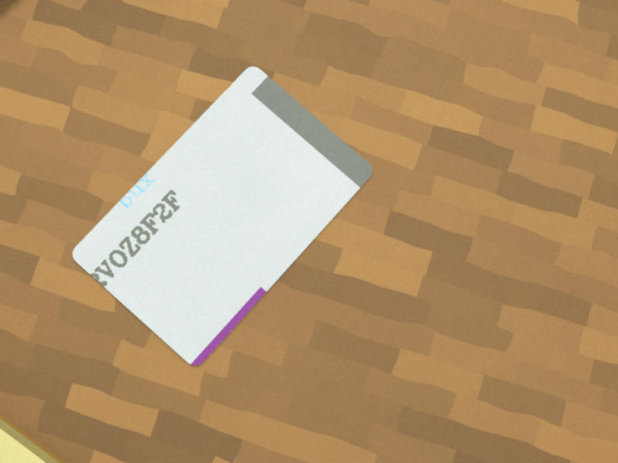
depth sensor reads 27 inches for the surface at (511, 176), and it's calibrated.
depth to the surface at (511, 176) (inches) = 27
